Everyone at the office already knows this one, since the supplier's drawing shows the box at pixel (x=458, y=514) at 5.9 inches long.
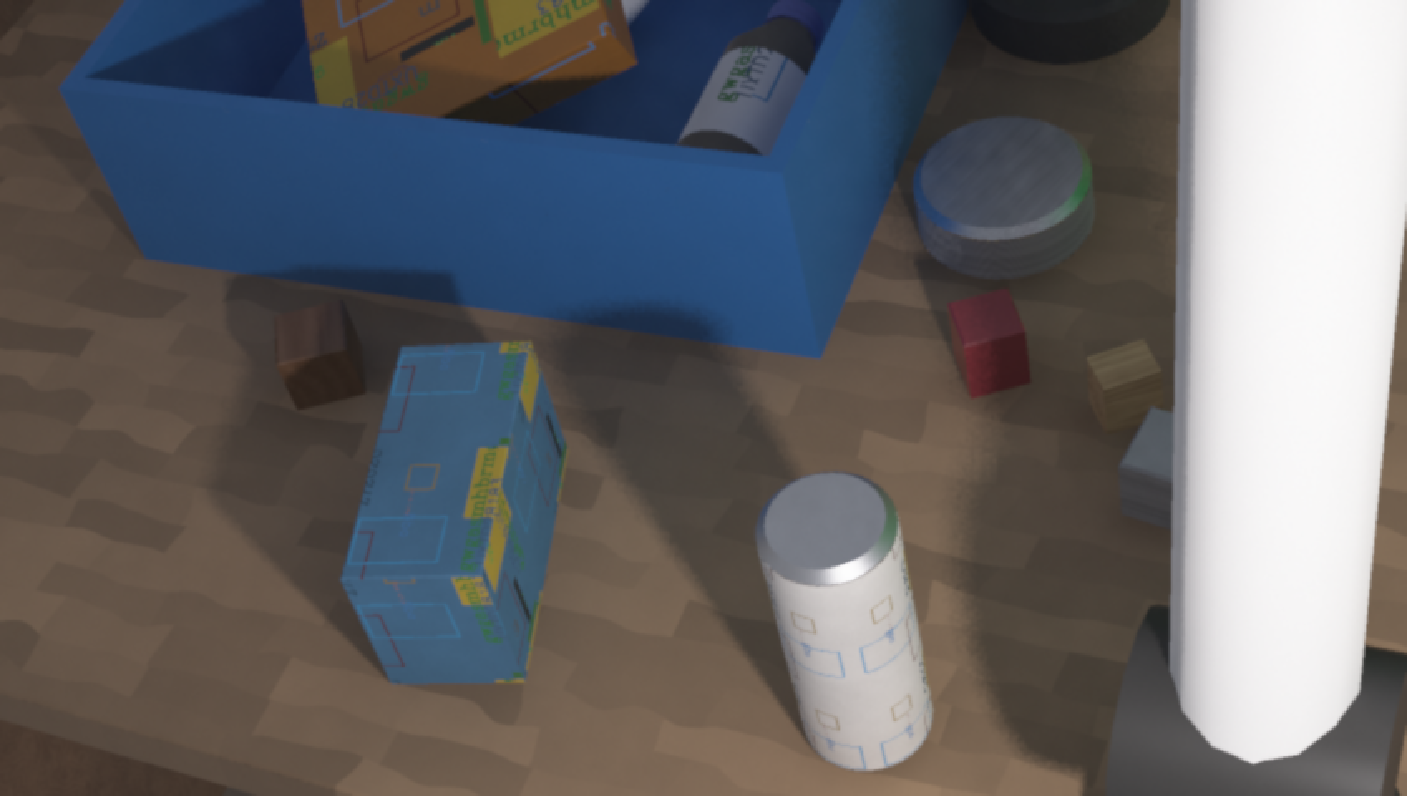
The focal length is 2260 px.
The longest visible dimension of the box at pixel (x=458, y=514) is 5.9 inches.
